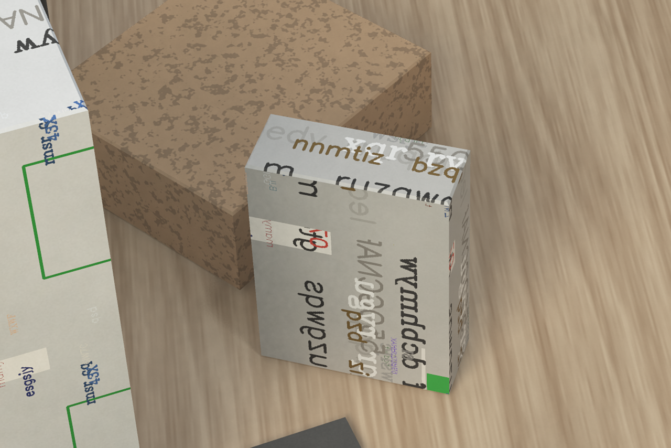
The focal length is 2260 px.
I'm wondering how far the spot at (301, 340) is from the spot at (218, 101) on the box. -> 10.4 centimeters.
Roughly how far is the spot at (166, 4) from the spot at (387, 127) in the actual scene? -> 10.1 centimeters.
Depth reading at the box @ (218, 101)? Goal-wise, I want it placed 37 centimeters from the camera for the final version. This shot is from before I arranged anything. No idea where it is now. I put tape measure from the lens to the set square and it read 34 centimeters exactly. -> 83.3 centimeters.
